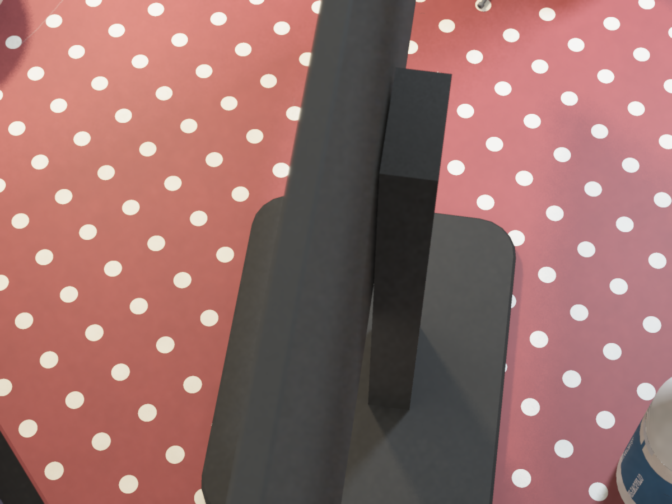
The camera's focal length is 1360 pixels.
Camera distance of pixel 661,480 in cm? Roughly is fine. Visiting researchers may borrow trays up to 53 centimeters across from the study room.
About 73 centimeters.
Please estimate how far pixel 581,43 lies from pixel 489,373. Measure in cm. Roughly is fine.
About 26 centimeters.
